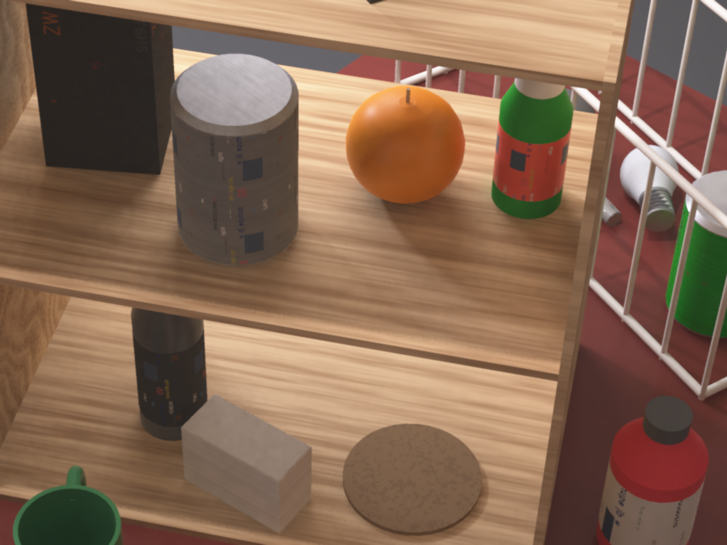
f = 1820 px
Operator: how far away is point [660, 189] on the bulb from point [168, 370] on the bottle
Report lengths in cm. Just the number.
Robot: 44.3
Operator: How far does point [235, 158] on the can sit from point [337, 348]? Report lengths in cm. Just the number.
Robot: 33.8
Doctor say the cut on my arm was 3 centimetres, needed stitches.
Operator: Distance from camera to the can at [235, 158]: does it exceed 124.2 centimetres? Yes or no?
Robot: no
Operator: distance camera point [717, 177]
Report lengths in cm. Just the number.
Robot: 133.7
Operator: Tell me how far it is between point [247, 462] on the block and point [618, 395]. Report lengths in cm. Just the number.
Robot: 29.6
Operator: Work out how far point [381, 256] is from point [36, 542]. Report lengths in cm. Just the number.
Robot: 29.3
